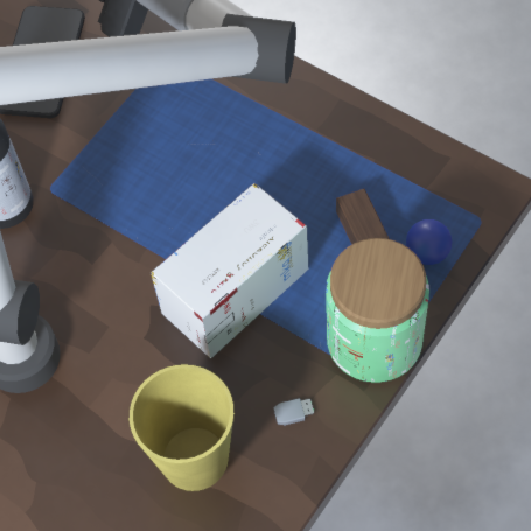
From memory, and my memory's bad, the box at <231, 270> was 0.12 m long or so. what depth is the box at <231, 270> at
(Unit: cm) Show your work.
True size ~ 14.7 cm
Opposite edges: (172, 322), (290, 214)
Size in the image = sqrt((290 - 172)**2 + (322 - 214)**2) = 160 px
Focal length ~ 1220 px
Depth = focal length * true size / size in the image = 1220 * 14.7 / 160 = 112.1 cm
